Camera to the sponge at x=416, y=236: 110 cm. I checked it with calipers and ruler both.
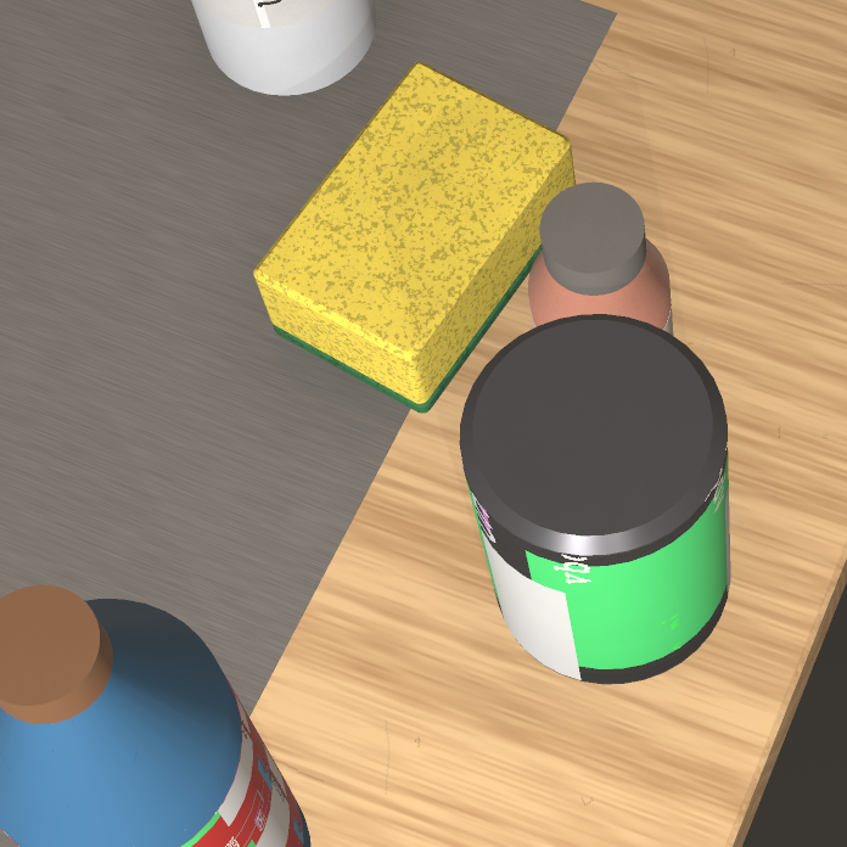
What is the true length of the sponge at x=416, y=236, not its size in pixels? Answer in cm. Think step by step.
Depth = 110.0 cm (as stated)
Edges: (327, 360), (510, 107)
Apparent size = sqrt((510 - 327)^2 + (360 - 107)^2) = 312 px
Focal length: about 2460 px
True size = depth * apparent size / focal length = 110.0 * 312 / 2460 = 14.0 cm
